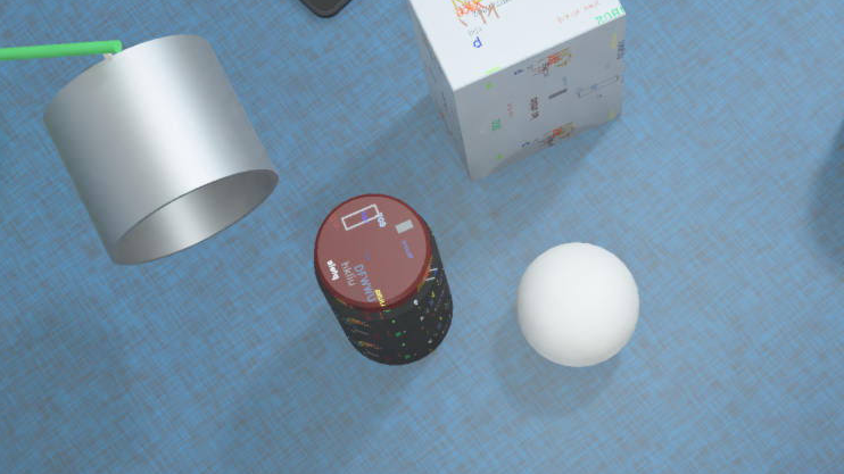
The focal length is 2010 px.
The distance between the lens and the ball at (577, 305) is 41.4 in.
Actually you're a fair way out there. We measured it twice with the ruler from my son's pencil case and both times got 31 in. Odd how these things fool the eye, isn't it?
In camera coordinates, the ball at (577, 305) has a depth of 31 in.
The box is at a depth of 29.5 in.
